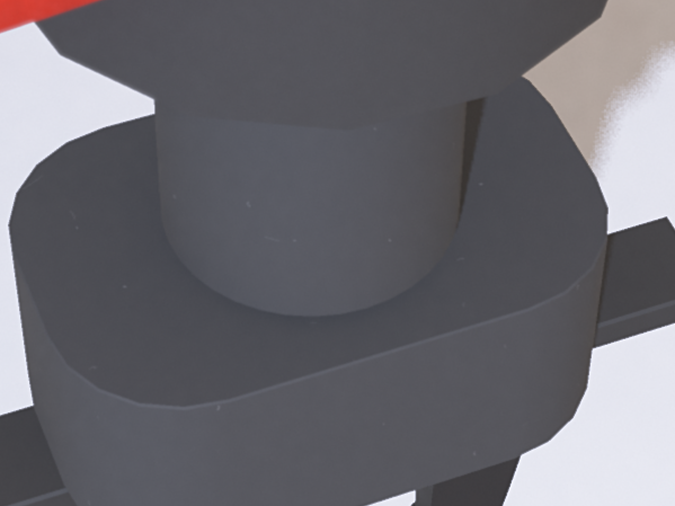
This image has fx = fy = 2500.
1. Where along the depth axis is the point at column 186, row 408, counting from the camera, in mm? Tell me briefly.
Roughly 336 mm from the viewpoint.
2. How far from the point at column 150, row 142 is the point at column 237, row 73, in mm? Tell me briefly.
That's roughly 88 mm.
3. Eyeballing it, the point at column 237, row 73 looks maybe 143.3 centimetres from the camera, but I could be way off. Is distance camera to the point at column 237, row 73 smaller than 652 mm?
Yes
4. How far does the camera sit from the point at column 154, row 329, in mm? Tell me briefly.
The point at column 154, row 329 sits about 345 mm away.
